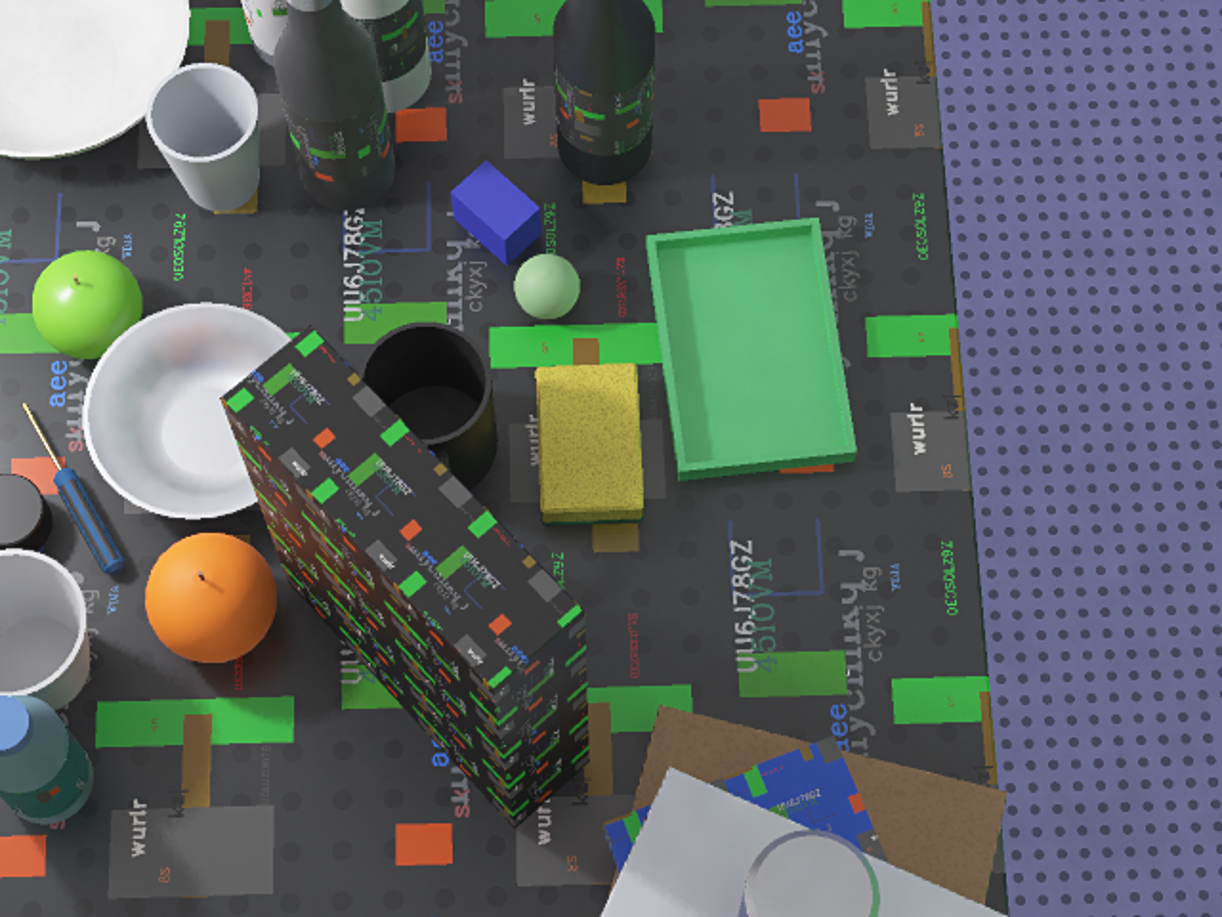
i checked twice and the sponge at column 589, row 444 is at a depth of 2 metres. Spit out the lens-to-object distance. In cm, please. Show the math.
Depth ≈ 200.0 cm, as given
No estimate is needed, so the answer is 200.0 cm.
